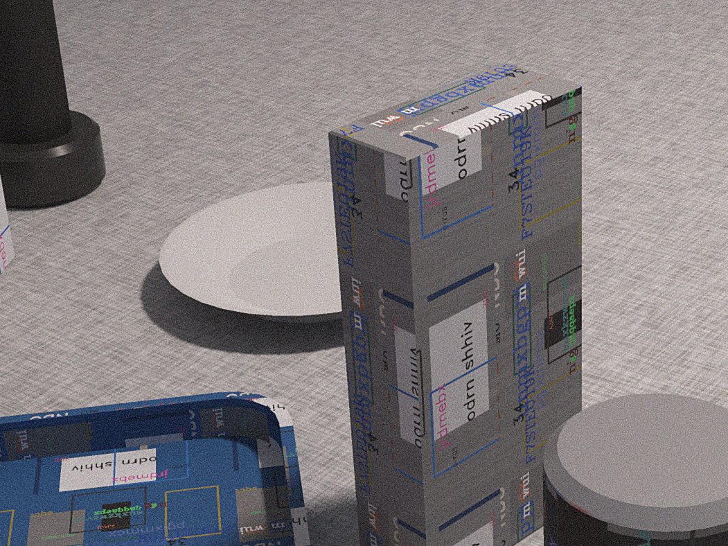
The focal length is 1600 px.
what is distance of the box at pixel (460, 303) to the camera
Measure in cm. The depth is 54.9 cm.
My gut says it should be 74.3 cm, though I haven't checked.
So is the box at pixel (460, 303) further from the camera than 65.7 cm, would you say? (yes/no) No.
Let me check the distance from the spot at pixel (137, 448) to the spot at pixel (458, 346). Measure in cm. They're about 19.2 cm apart.
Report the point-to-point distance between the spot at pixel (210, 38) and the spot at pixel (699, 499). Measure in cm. About 81.2 cm, straight-line.
